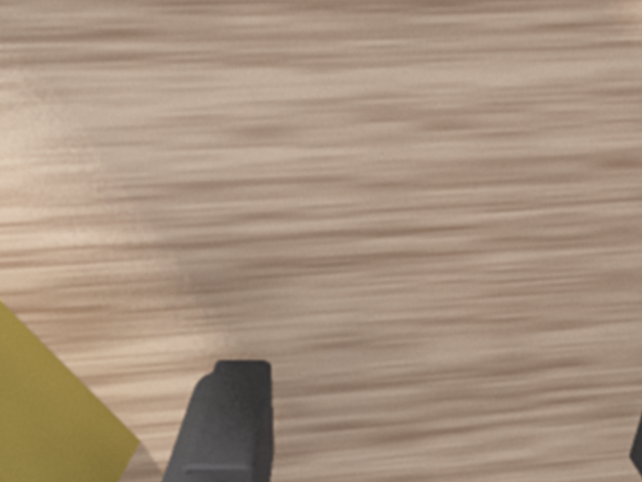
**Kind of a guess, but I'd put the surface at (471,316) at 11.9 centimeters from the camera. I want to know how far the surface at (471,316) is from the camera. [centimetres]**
approx. 12.9 centimeters

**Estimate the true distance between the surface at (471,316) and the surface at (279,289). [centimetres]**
approx. 4.3 centimeters

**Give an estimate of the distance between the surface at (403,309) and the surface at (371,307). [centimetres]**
approx. 0.7 centimeters

